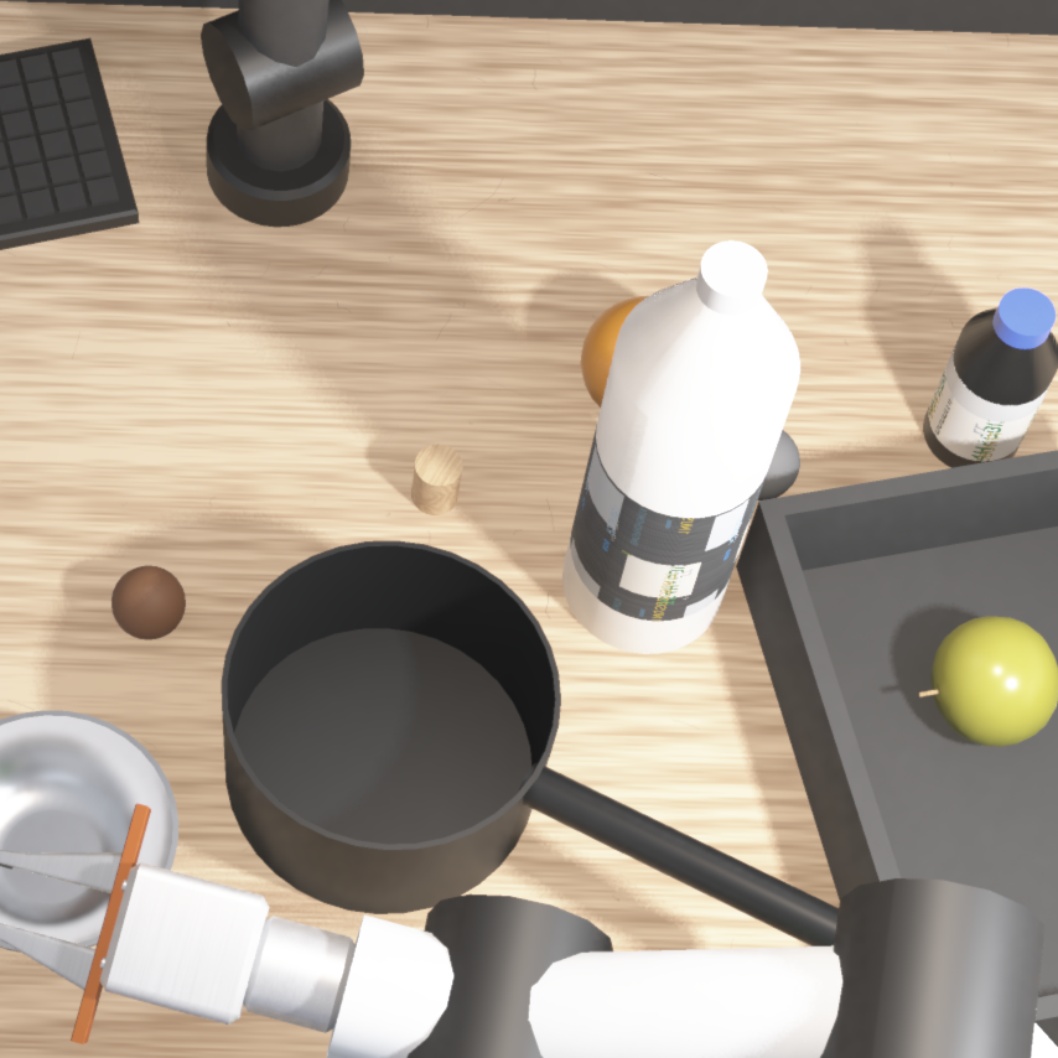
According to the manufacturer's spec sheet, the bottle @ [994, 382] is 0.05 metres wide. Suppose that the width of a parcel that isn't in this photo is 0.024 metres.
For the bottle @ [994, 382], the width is 0.05 metres.
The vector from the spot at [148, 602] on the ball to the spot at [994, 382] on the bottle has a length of 0.44 metres.
